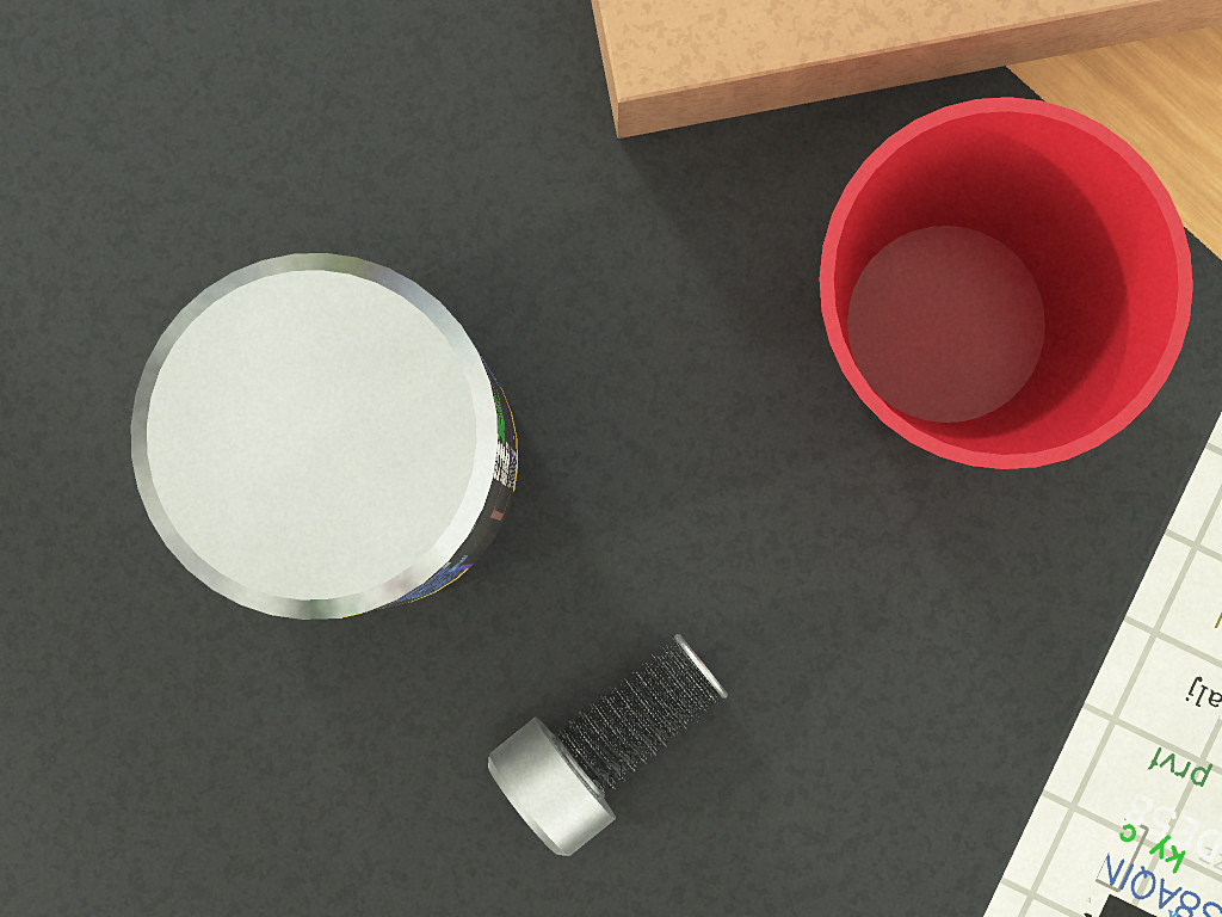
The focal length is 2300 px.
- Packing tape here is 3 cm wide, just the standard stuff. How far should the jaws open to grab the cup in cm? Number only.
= 7.8
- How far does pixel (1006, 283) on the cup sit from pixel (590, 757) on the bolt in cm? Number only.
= 15.5
